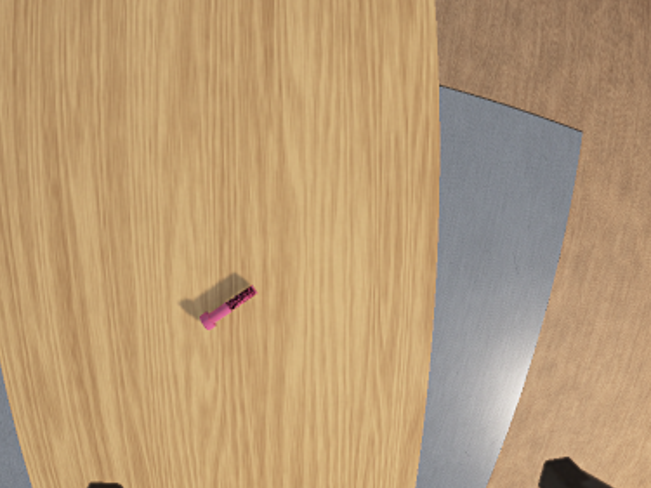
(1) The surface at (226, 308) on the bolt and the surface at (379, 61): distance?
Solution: approx. 20.1 cm
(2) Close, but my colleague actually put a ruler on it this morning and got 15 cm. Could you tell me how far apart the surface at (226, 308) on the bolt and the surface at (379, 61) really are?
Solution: 15 cm
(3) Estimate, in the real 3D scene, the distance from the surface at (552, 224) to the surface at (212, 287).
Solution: approx. 20 cm
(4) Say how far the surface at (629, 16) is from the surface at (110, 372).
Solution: approx. 103 cm
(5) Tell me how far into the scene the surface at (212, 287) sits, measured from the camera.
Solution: approx. 25.3 cm
